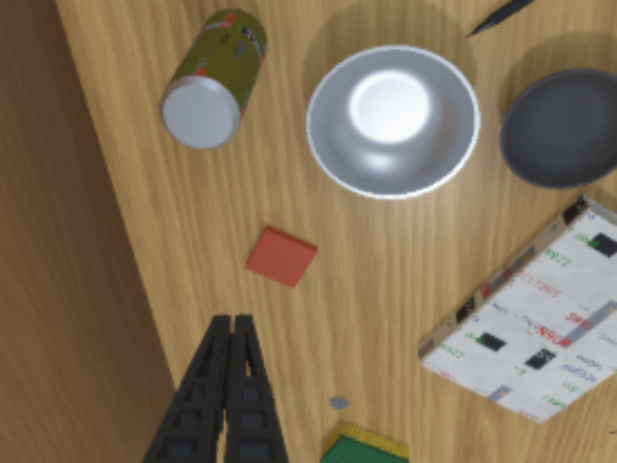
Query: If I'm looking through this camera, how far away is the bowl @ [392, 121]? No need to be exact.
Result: About 55 centimeters
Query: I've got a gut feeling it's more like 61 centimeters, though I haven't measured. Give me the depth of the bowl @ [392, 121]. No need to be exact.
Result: About 55 centimeters
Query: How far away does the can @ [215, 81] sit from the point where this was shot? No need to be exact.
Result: About 40 centimeters
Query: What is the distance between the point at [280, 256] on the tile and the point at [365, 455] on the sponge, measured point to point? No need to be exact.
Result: About 31 centimeters
